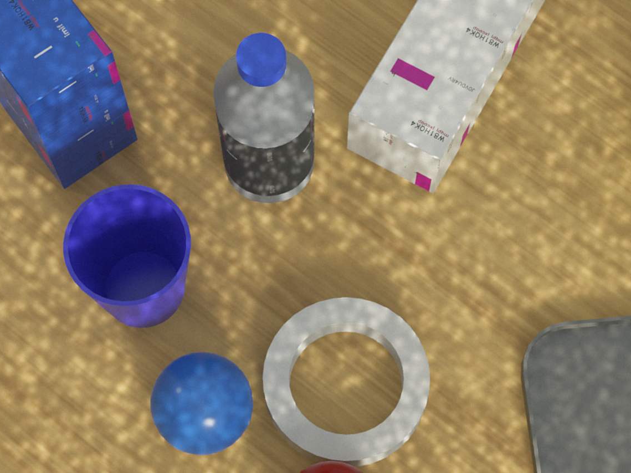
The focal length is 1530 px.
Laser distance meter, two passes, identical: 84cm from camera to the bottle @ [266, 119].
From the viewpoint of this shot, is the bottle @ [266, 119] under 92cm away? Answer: Yes.
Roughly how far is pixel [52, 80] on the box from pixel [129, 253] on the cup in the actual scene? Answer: 14.1cm.
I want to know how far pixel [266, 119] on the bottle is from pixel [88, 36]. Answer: 10.8cm.
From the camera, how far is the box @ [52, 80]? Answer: 83.5cm.
